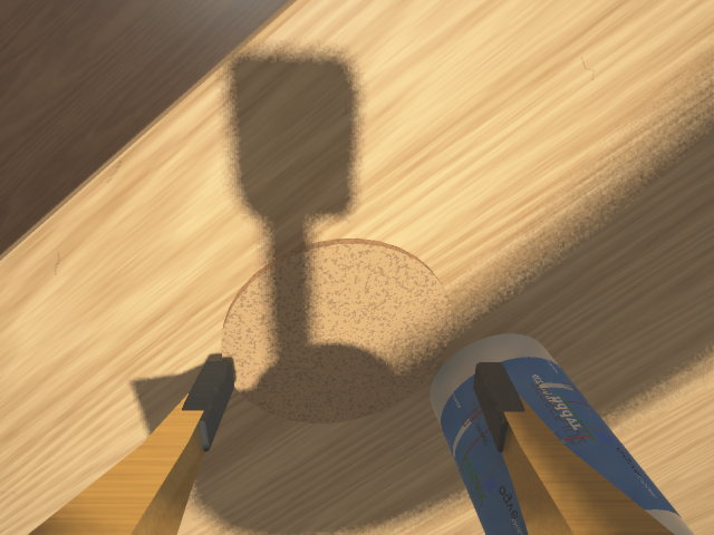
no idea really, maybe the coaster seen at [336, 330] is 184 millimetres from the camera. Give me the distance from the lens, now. 168 millimetres
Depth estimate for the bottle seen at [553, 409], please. 157 millimetres
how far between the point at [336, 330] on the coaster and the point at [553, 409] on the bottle 84 millimetres
